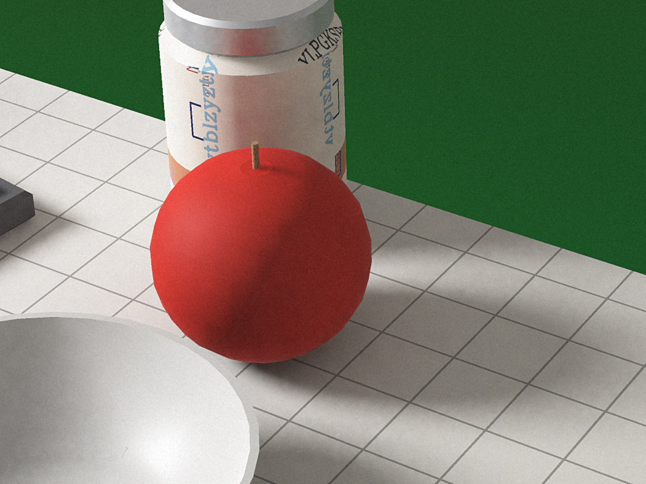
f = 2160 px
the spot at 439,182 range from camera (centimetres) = 266
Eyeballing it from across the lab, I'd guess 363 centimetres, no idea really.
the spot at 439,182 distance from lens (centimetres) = 266
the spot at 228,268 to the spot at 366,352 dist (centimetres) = 8
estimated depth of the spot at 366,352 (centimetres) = 79
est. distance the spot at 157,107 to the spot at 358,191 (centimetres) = 197
